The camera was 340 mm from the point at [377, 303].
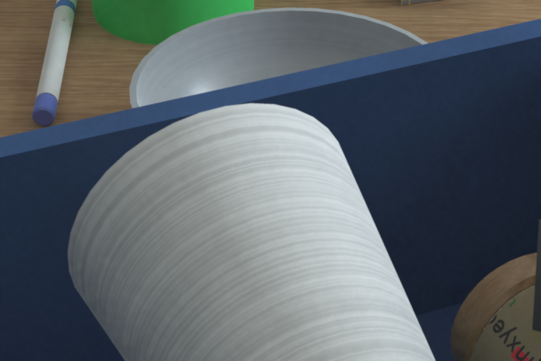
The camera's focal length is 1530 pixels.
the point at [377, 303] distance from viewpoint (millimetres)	340
